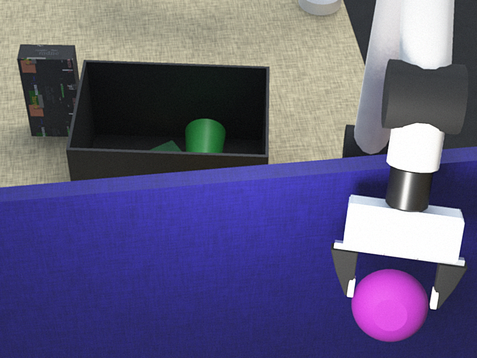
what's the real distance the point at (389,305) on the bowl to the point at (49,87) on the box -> 81cm
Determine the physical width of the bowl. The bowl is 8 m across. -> That 8 m doesn't fit this picture. I'd estimate 8cm.
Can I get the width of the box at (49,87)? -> 8.9cm
